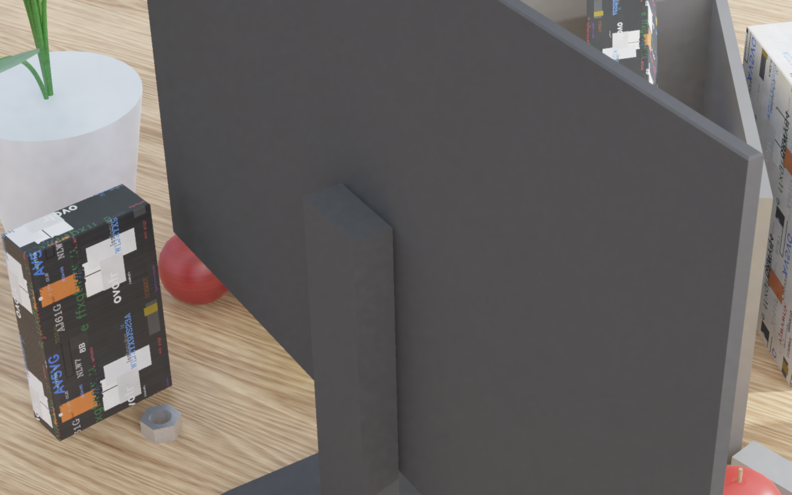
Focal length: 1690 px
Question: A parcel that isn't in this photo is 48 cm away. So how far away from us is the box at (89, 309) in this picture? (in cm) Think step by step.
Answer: Actual size ≈ 10.3 cm
Endpoints: (18, 325), (162, 299)
Apparent size = √((162 − 18)² + (325 − 299)²) = 146 px
Distance = focal length × actual size ÷ apparent size = 1690 × 10.3 ÷ 146 = 119.2 cm
